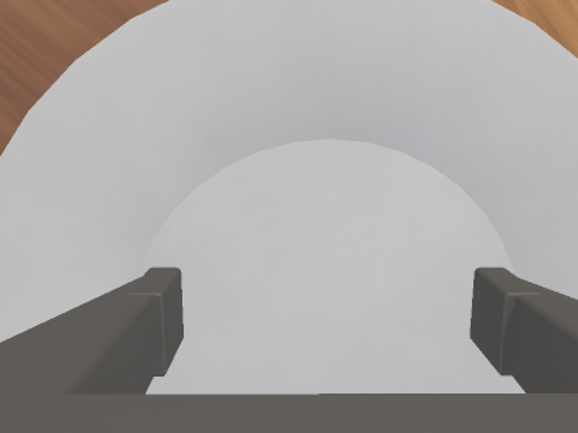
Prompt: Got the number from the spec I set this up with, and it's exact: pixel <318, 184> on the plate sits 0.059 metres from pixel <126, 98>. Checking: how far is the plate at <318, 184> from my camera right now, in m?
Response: Around 0.154 metres.

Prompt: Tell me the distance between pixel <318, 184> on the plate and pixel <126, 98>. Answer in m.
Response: 0.059 metres.

